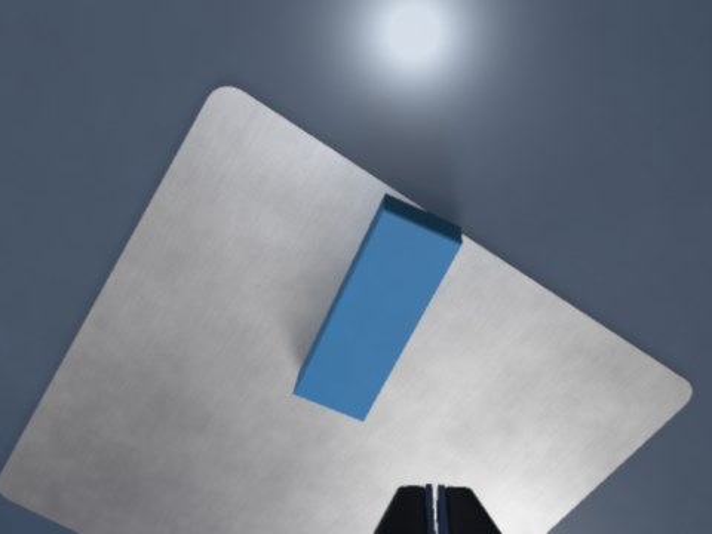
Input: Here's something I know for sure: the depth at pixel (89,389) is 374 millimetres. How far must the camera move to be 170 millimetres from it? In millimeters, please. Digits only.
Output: 204
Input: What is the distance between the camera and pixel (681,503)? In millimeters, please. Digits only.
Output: 375
